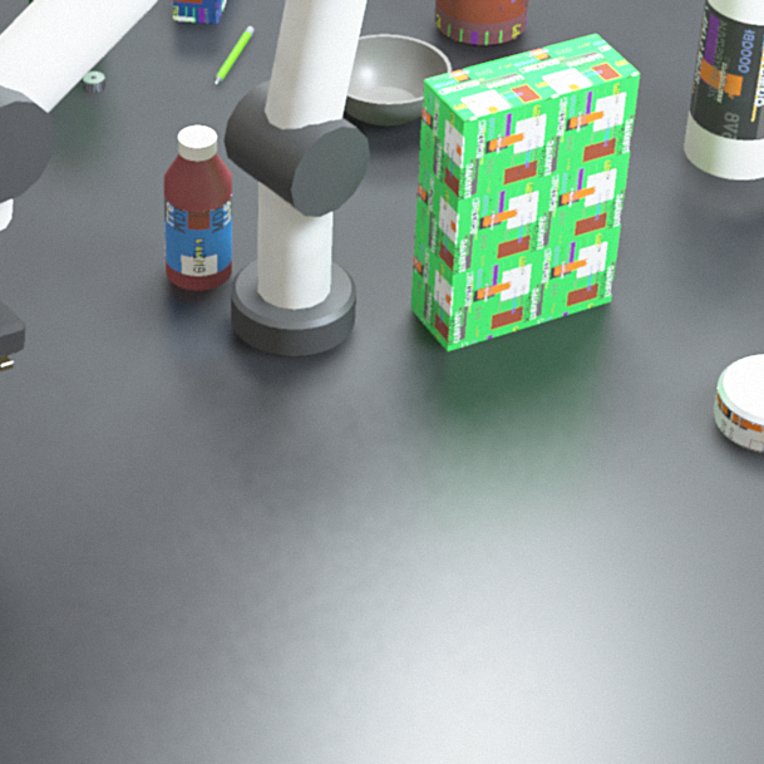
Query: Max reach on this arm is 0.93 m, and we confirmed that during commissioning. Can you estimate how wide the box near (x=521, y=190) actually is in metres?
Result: 0.17 m or so.
